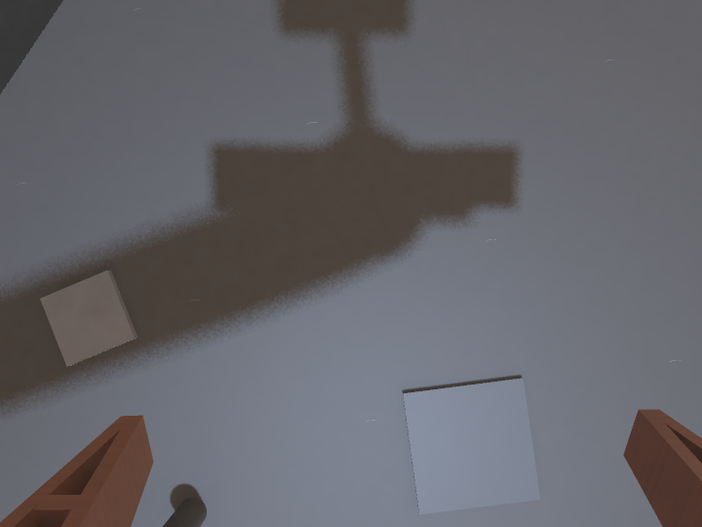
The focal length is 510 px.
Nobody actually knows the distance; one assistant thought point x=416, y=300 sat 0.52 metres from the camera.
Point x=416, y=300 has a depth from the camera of 0.381 metres.
